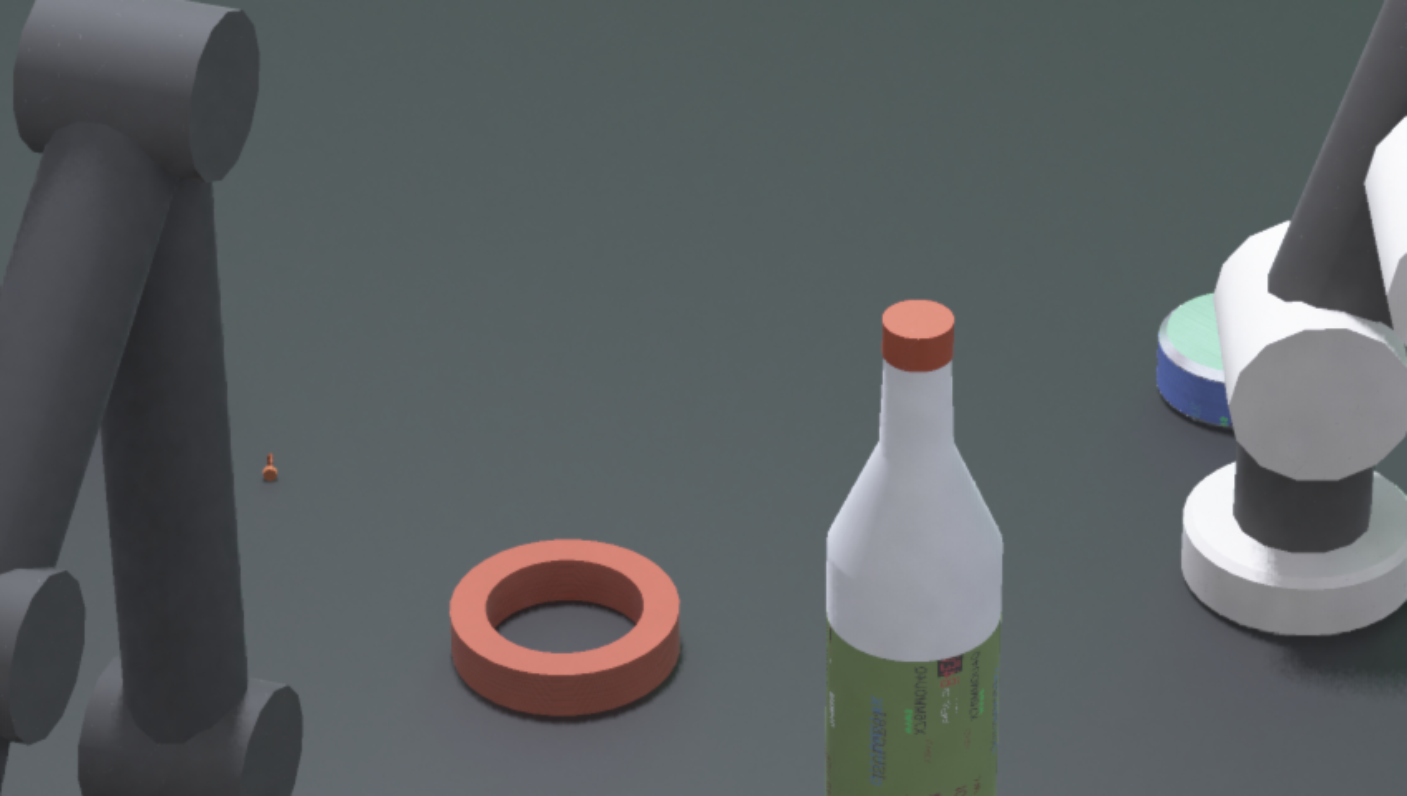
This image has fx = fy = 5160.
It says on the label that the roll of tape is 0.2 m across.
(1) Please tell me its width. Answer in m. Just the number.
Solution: 0.2
